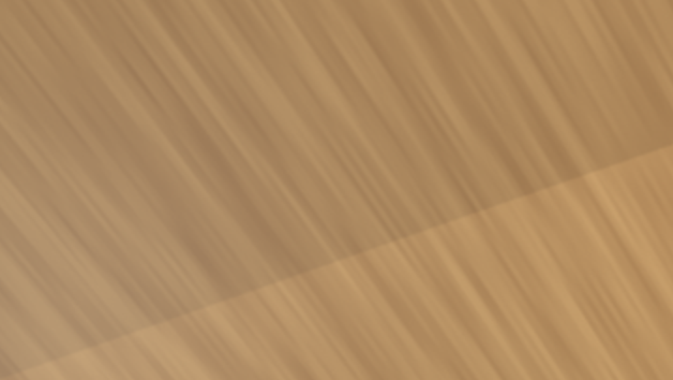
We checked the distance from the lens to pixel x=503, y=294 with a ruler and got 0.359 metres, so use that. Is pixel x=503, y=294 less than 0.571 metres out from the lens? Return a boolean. True
